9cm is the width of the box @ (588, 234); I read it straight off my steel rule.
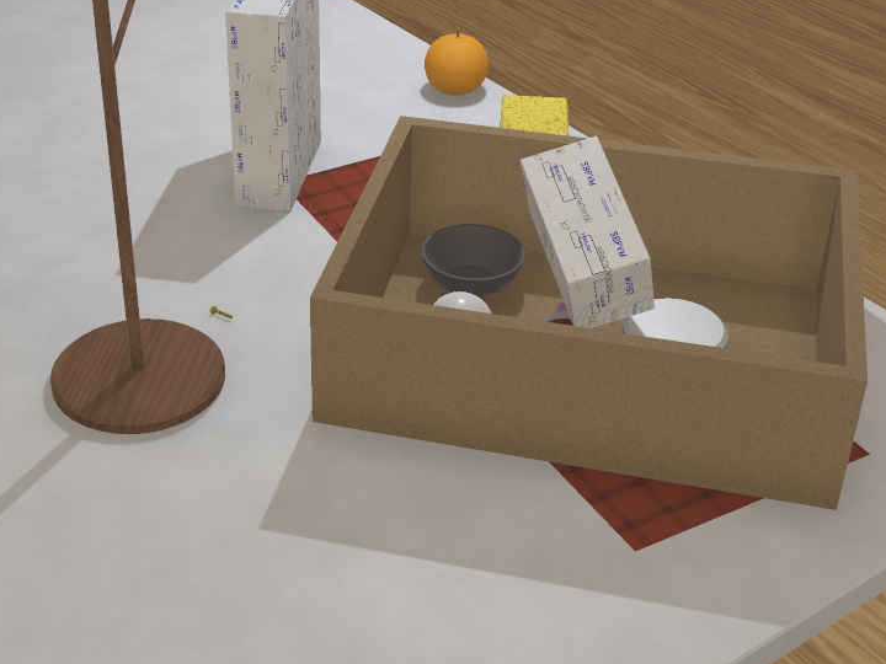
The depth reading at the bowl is 166cm.
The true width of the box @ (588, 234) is 9cm.
